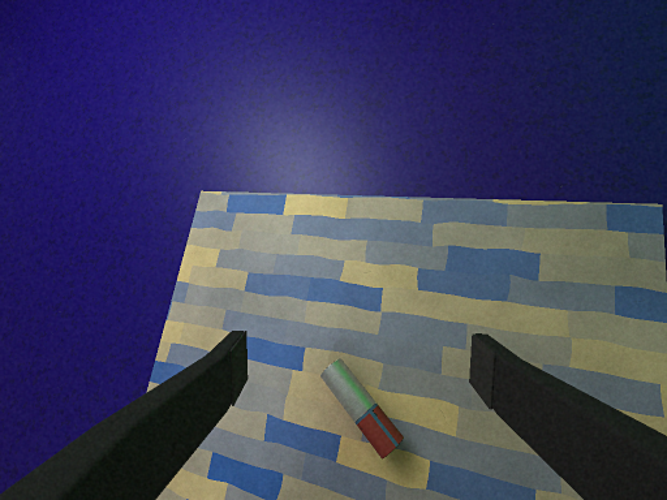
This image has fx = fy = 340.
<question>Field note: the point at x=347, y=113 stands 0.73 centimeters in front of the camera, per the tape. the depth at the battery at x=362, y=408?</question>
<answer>24 centimeters</answer>
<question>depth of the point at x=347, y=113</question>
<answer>It looks closer to 33.8 centimeters, so I'd double-check that 0.73 centimeters.</answer>
